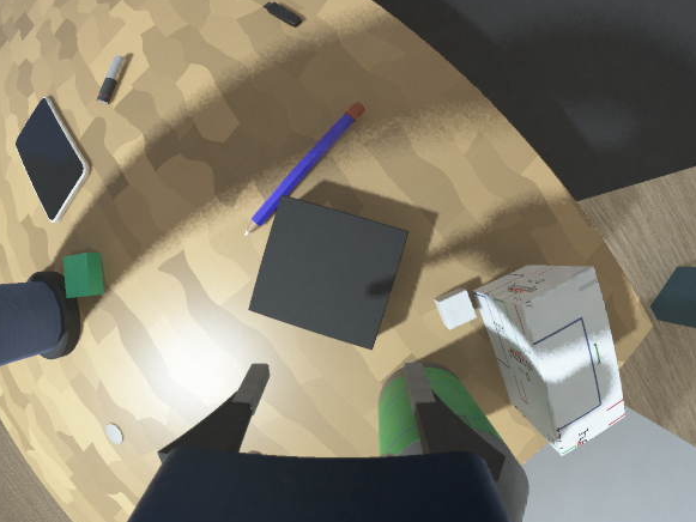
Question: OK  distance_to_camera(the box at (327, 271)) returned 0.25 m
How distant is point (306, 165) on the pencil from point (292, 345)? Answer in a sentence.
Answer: I get 0.15 m.

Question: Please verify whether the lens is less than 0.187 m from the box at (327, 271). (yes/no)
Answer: No

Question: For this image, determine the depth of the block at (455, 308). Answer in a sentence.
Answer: The depth is 0.26 m.

